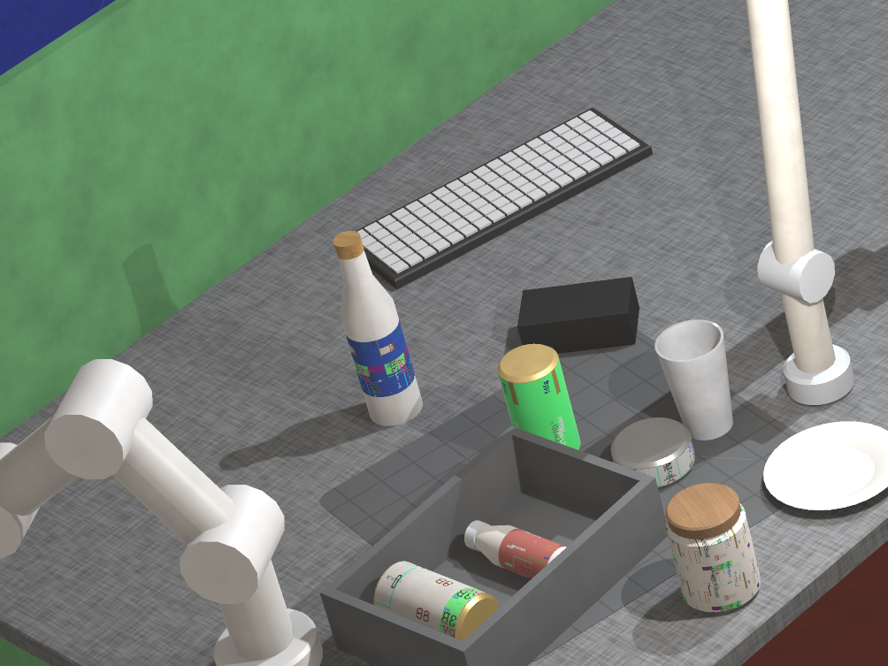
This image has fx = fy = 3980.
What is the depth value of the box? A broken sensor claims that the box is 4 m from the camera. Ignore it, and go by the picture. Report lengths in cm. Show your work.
Physical span ≈ 7.9 cm
Endpoints: (574, 283), (582, 350)
Apparent span = √((582 − 574)² + (350 − 283)²) = 67 px
Depth = focal length × physical span ÷ apparent span = 3980 × 7.9 ÷ 67 = 469.3 cm
